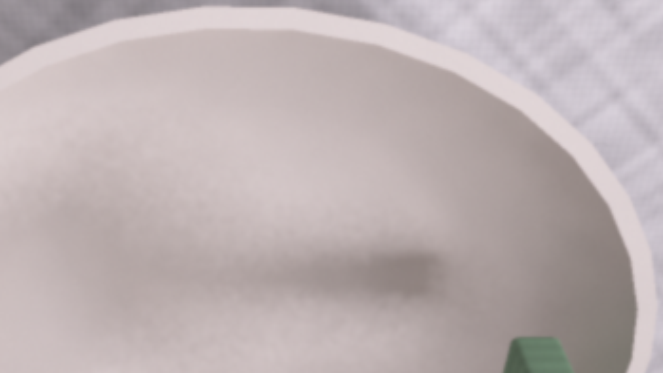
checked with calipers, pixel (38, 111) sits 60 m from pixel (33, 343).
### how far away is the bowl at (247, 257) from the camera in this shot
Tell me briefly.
Estimated at 161 mm.

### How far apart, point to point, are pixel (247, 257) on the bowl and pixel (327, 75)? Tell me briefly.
Roughly 48 mm in a straight line.

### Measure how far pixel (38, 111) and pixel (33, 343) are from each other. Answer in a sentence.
60 m can't be right. It looks like about 60 mm.

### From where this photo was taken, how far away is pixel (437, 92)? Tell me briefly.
Somewhere near 124 mm.

